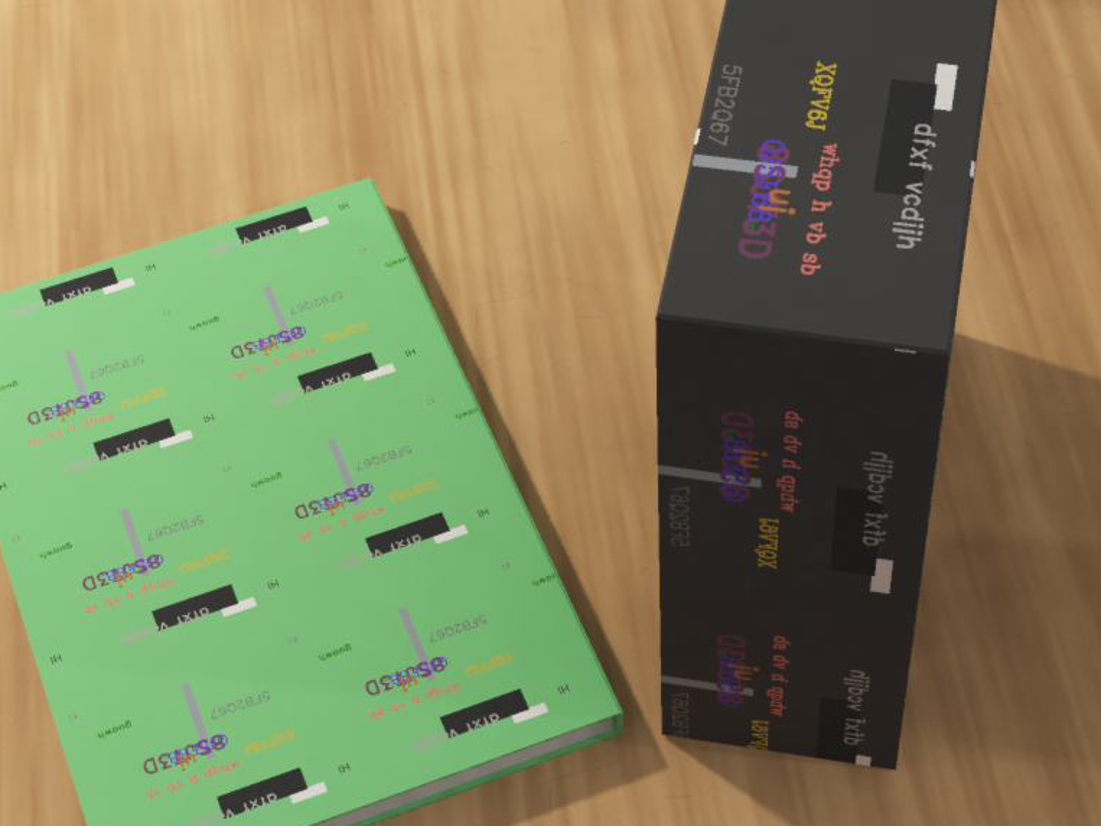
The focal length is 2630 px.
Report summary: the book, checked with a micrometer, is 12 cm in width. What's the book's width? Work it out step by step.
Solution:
True span ≈ 12.0 cm, as given
Answer: 12.0 cm
